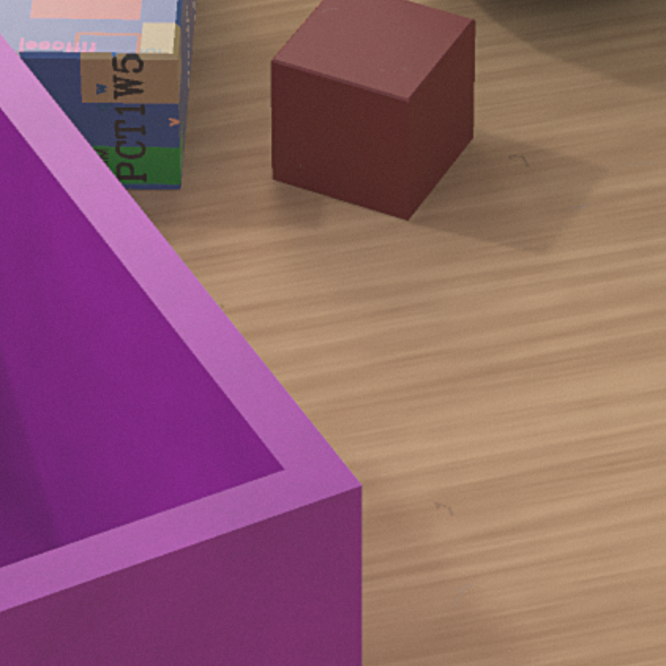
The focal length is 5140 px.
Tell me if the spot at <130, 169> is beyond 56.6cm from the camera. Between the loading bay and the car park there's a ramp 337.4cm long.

yes

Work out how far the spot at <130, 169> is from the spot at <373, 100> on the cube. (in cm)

4.4cm

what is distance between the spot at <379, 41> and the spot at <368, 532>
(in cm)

9.6cm

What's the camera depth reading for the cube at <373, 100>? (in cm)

83.3cm

